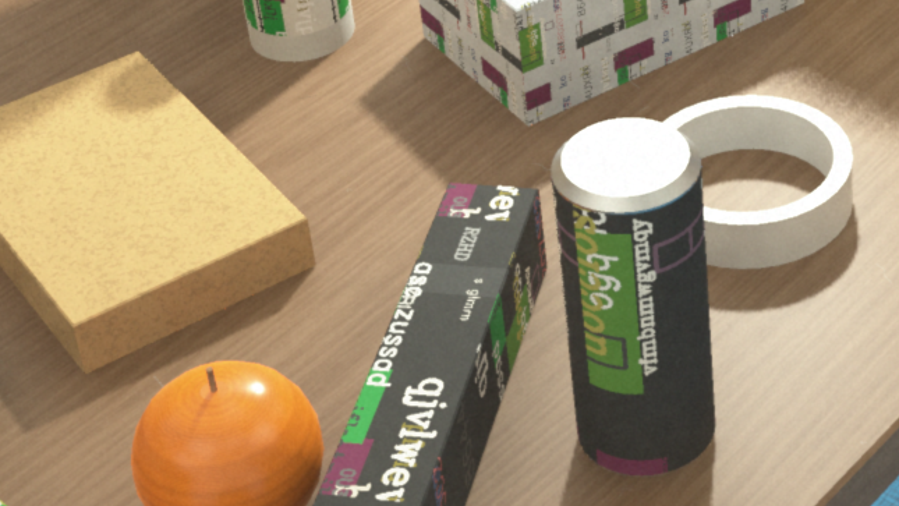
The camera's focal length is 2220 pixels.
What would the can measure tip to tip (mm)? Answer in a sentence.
Along its longest axis, the can measures 138 mm.
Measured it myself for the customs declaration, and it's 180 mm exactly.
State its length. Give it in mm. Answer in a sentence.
The true length of the can, not its pixel size, is 180 mm.
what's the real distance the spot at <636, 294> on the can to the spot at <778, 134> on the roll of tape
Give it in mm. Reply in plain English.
Straight-line distance, the spot at <636, 294> on the can to the spot at <778, 134> on the roll of tape: 294 mm.
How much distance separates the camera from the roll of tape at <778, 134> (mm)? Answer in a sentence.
The z-distance from the camera to the roll of tape at <778, 134> is 1293 mm.
